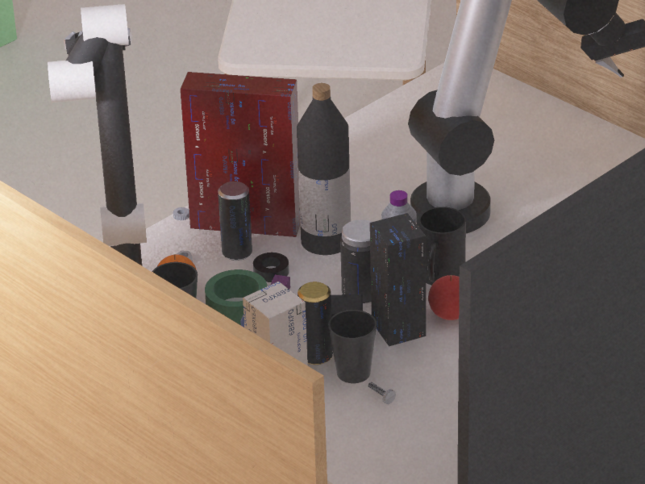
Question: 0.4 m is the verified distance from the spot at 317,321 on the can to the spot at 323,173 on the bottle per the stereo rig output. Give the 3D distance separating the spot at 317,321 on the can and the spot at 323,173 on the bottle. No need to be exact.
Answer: 0.4 m

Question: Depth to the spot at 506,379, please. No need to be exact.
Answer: 3.9 m

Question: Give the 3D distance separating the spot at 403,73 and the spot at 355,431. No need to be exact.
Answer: 1.8 m

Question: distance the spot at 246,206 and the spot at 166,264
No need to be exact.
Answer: 0.3 m

